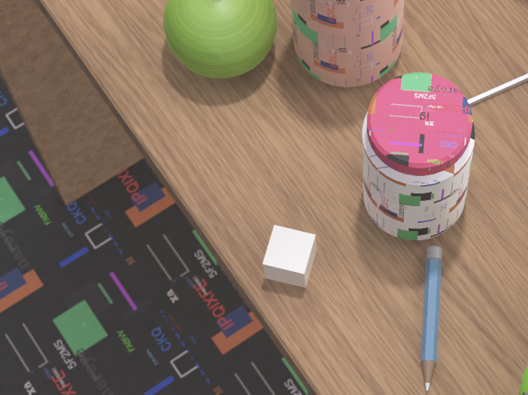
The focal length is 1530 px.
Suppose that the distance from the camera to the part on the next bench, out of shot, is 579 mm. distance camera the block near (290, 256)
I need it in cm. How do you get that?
Actual span: about 2.7 cm
Edges: (267, 250), (312, 261)
Span in the image = sqrt((312 - 267)^2 + (261 - 250)^2) = 46 px
Depth = focal length * actual span / span in the image = 1530 * 2.7 / 46 = 89.8 cm
